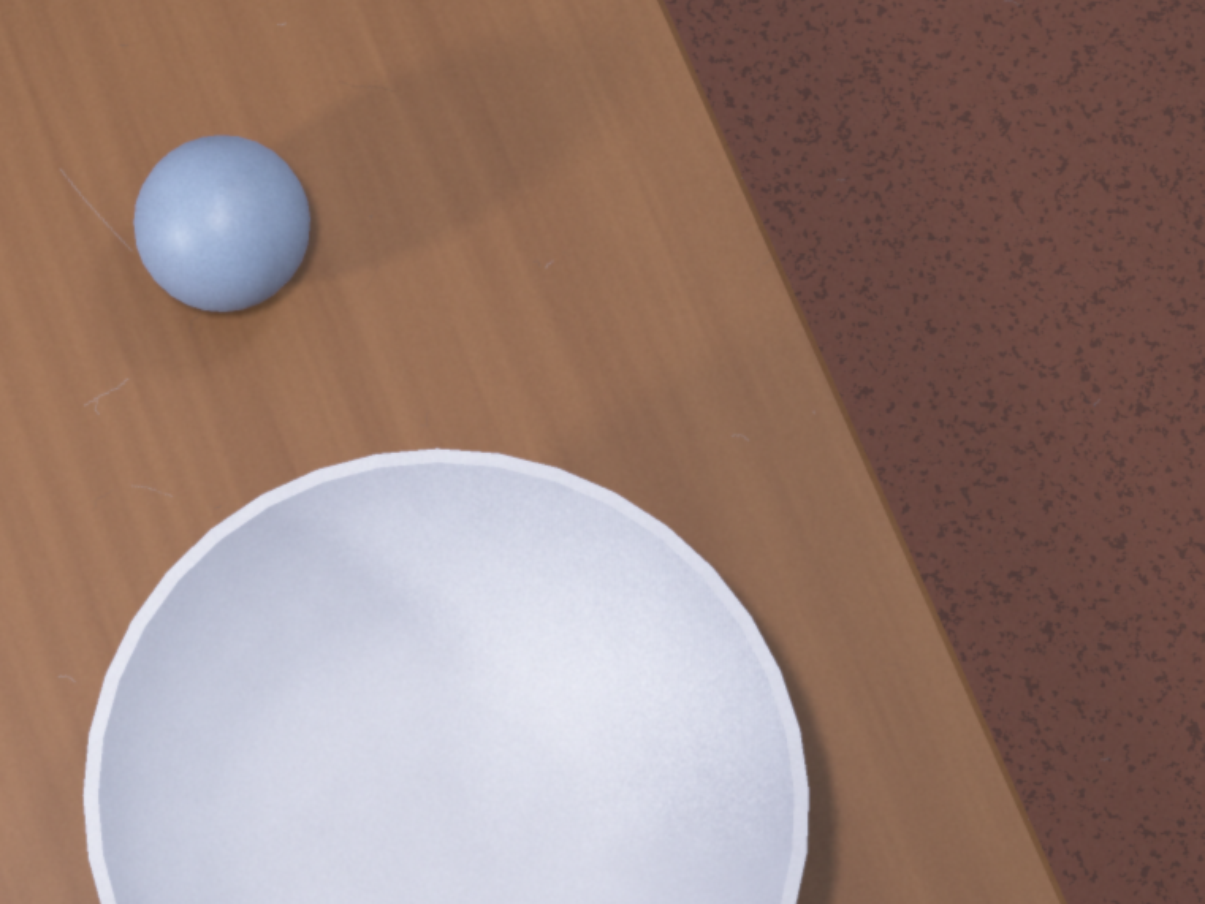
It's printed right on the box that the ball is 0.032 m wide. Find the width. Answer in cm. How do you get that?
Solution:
Physical size ≈ 3.2 cm (your figure)
No estimate is needed, so the answer is 3.2 cm.
